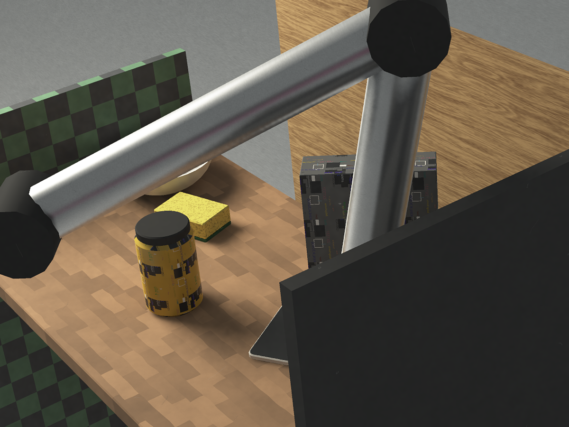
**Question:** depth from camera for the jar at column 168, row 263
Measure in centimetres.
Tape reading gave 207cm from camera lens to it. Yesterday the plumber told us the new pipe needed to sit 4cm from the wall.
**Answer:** 207cm

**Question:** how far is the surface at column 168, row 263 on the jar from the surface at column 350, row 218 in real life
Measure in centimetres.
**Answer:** roughly 56cm

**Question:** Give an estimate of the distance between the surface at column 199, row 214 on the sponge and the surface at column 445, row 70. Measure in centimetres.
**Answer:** roughly 53cm

